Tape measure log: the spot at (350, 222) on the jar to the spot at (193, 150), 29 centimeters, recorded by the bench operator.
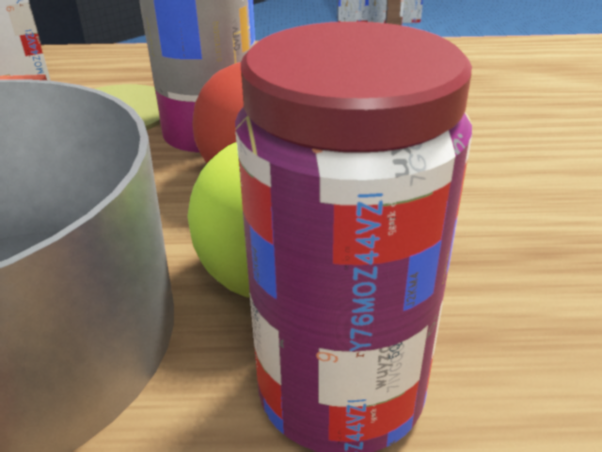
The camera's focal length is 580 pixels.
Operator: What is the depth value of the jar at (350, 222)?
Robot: It's 15.7 centimeters away.
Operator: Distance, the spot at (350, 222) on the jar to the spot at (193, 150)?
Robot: It's 29 centimeters, as stated.
